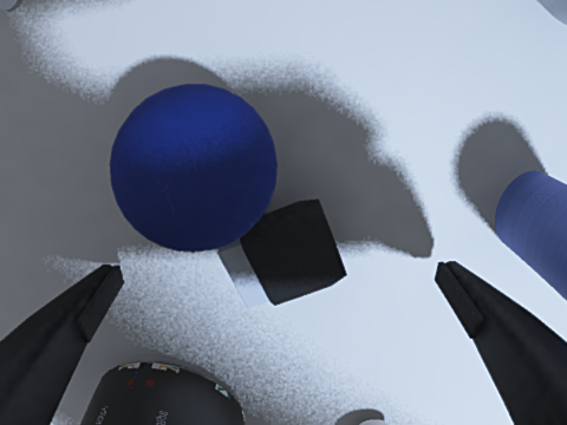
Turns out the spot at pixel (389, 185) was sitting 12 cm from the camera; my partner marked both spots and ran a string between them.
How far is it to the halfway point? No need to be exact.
6 cm
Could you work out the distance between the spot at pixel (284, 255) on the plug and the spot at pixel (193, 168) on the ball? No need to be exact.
5 cm
